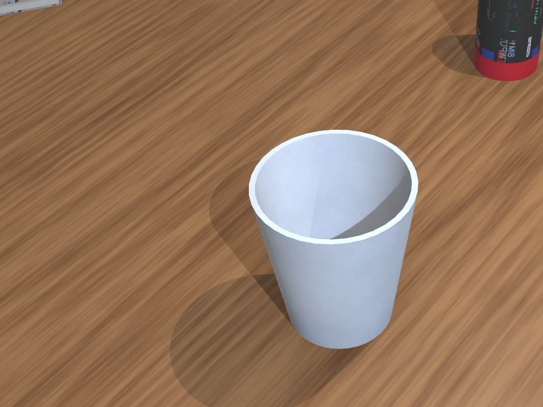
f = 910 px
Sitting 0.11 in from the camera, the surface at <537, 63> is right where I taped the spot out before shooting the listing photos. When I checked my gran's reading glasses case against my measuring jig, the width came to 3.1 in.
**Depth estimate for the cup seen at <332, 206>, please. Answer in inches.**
about 19.2 in

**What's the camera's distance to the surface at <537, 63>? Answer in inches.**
Roughly 25 in. The 0.11 in figure must have the wrong number or unit.

